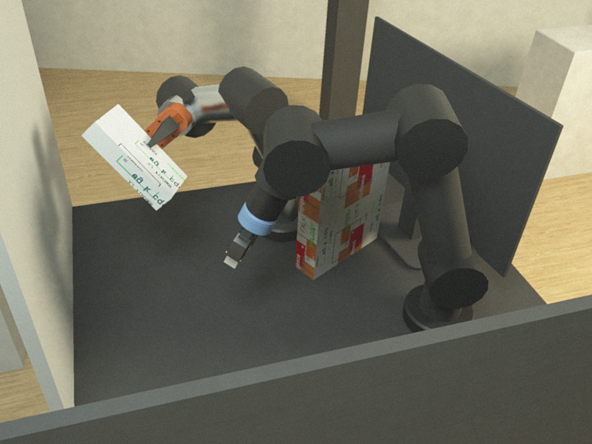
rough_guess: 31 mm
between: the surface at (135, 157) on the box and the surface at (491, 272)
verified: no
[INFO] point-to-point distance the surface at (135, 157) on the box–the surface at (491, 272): 780 mm
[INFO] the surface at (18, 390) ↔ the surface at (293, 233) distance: 1074 mm
